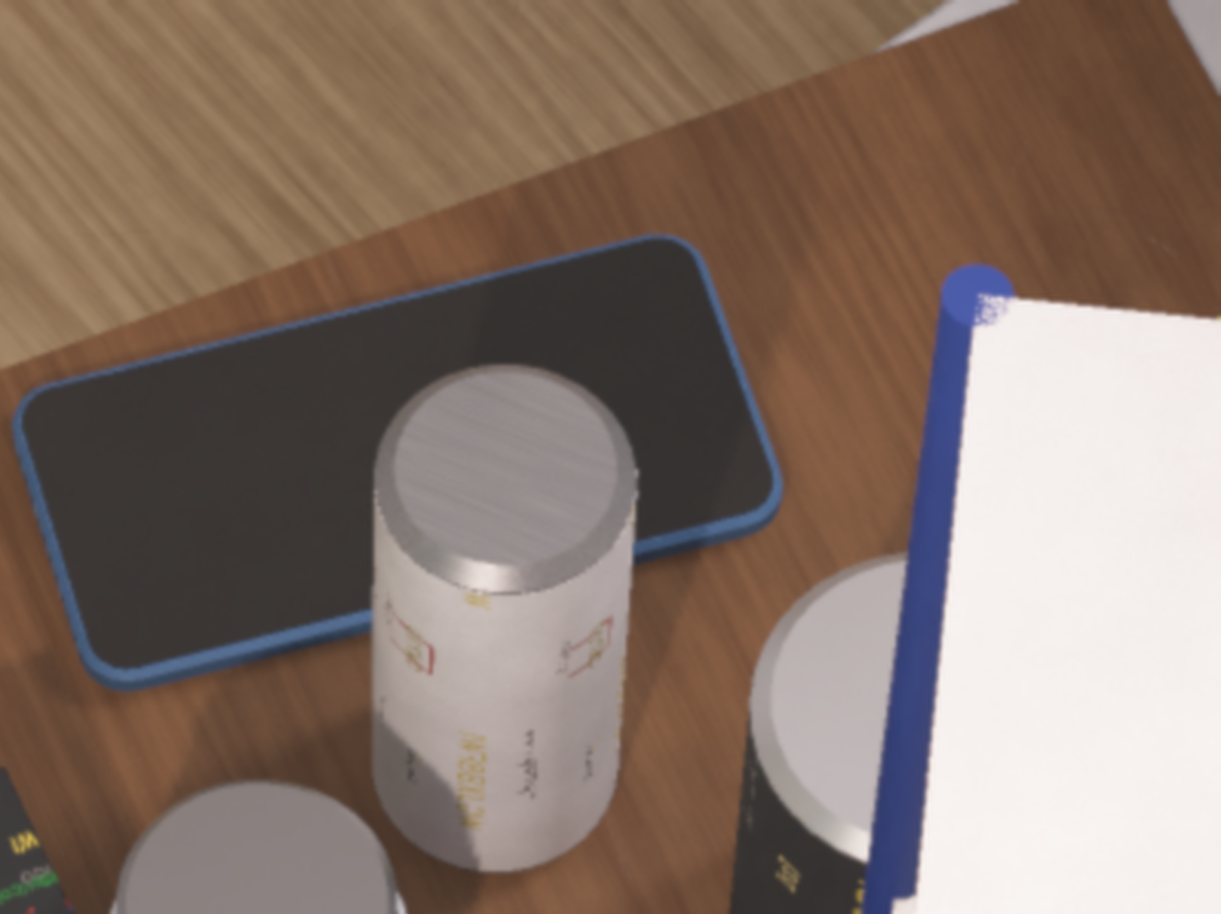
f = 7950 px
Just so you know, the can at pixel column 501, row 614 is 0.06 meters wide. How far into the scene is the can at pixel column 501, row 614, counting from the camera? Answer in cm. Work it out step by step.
Real size ≈ 6.0 cm (given)
Endpoints: (376, 617), (628, 621)
Size in pixels = √((628 - 376)² + (621 - 617)²) = 252 px
Depth = focal length · real size / size in pixels = 7950 · 6.0 / 252 = 189.3 cm
